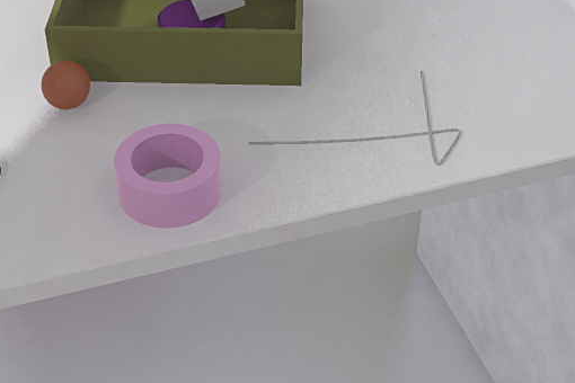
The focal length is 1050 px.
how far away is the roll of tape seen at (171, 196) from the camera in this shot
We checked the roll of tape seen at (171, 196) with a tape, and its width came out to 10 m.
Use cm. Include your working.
10 m can't be right, so I'll go by the picture.
True size ≈ 10.5 cm
Edges: (117, 178), (220, 173)
Apparent size = sqrt((220 - 117)^2 + (178 - 173)^2) = 103 px
Depth = focal length * true size / apparent size = 1050 * 10.5 / 103 = 107.0 cm
